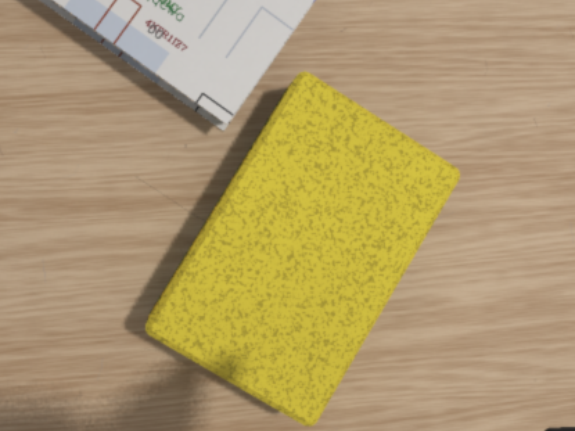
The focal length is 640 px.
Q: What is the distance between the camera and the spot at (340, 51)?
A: 23.5 cm.
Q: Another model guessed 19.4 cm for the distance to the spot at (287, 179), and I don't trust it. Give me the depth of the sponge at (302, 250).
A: 20.6 cm.
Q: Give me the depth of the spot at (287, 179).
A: 20.6 cm.
